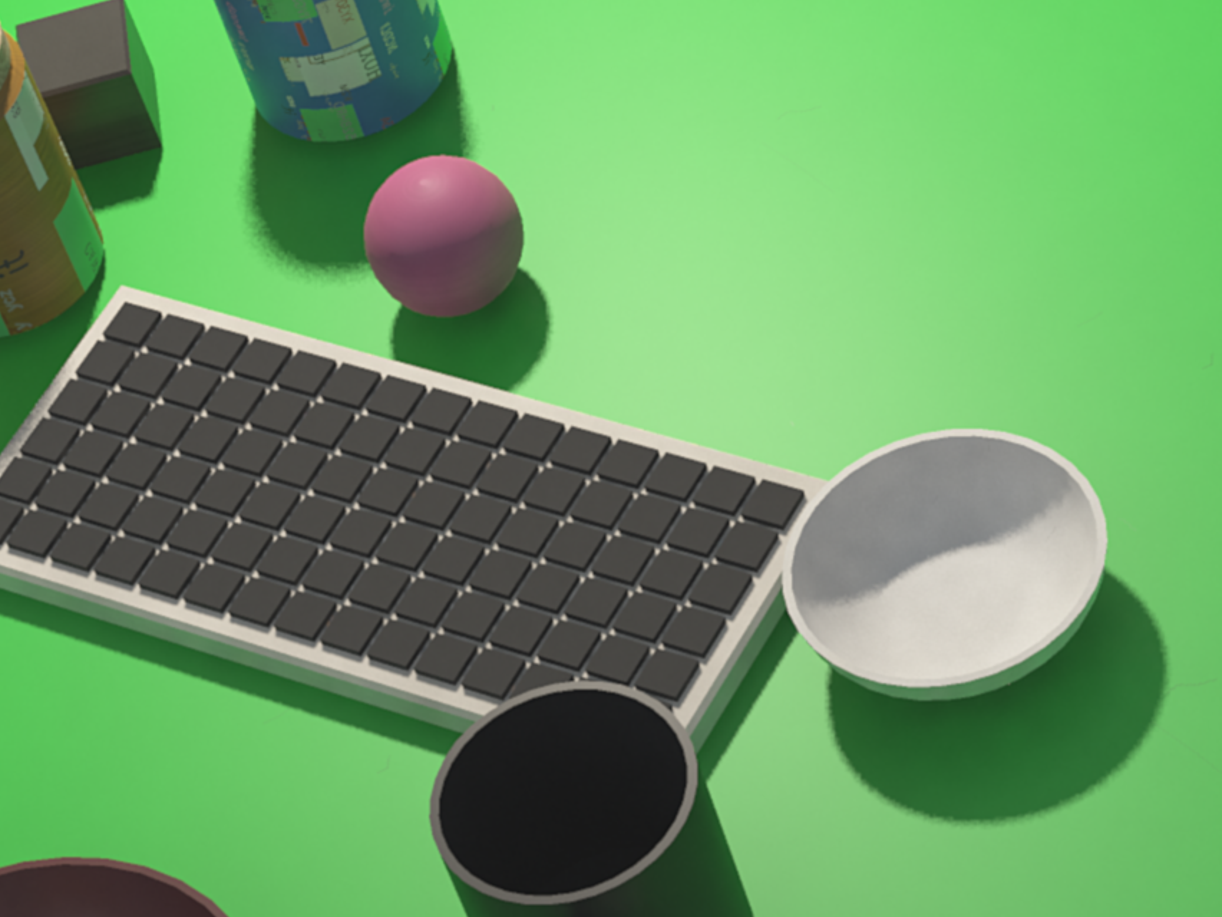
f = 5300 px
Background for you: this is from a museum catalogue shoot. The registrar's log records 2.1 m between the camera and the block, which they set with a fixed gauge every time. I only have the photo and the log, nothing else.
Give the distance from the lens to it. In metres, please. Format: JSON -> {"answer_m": 2.1}
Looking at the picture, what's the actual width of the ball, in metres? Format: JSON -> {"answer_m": 0.06}
